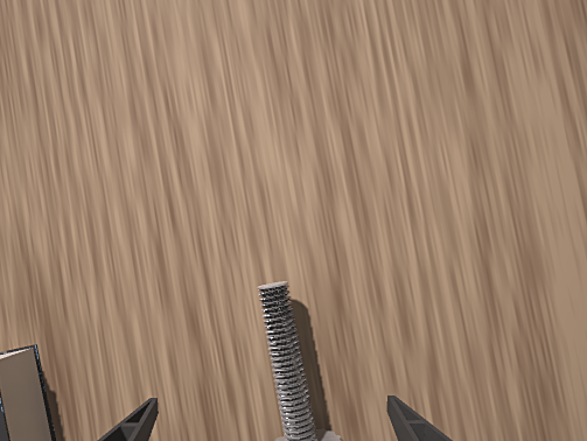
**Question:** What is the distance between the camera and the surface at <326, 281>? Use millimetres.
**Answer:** 219 mm from the camera.

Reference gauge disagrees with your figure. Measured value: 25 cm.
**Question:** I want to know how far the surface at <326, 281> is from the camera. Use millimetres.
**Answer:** The stated value is 250 mm.

